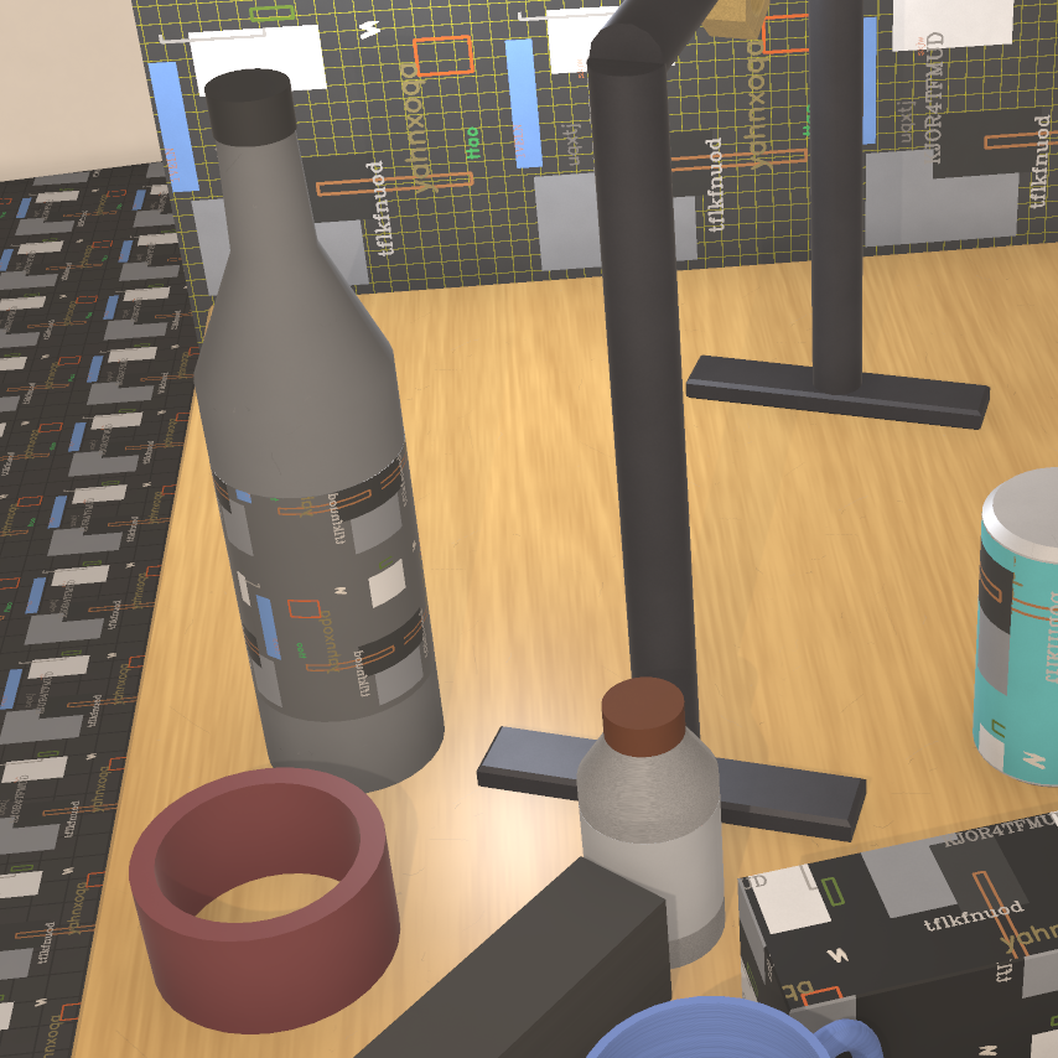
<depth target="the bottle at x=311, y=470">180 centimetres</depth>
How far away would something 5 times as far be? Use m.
9 m
